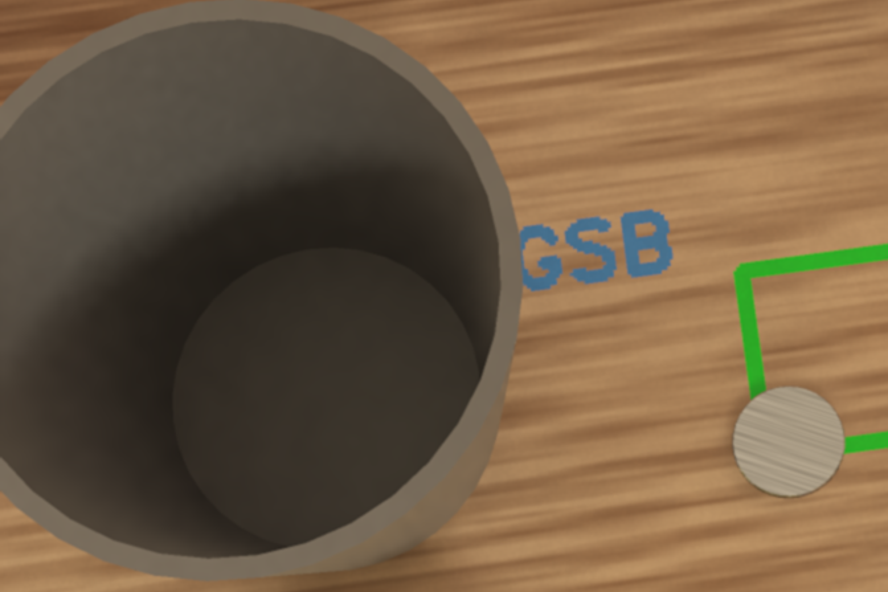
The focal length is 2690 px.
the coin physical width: 1.8 centimeters
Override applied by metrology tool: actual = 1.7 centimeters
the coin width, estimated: 1.7 centimeters
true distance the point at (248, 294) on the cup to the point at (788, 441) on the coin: 8.7 centimeters
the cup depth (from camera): 41.9 centimeters
